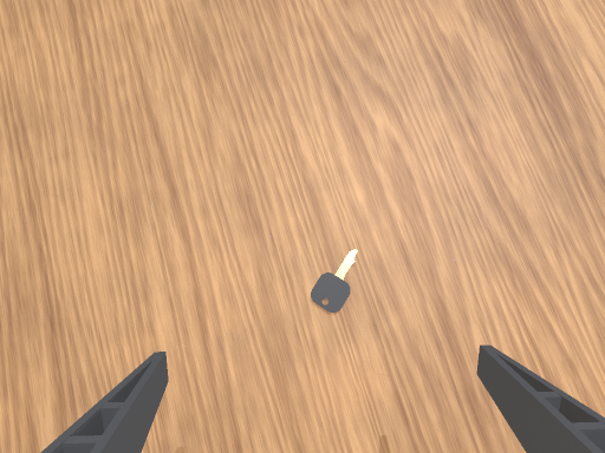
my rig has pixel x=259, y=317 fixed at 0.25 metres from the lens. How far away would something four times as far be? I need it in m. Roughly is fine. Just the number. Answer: 1
